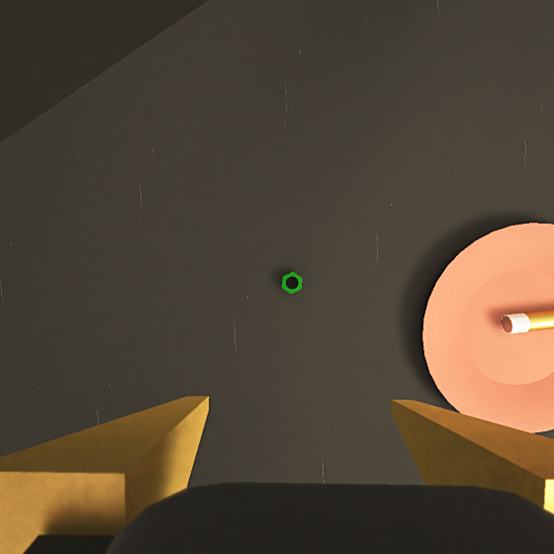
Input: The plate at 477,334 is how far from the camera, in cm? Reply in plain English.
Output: Close to 37 centimetres.
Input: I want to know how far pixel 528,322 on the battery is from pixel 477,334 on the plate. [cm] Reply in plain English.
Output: It comes to 4.6 centimetres.
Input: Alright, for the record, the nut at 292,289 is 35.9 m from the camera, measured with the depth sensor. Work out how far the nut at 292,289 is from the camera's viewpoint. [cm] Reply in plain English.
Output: That 35.9 m doesn't fit this picture. I'd estimate 35.9 centimetres.
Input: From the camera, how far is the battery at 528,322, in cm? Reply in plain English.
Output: The depth is 35.1 centimetres.
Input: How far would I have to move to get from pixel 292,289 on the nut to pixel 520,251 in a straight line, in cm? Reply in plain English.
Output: Roughly 22.6 centimetres.
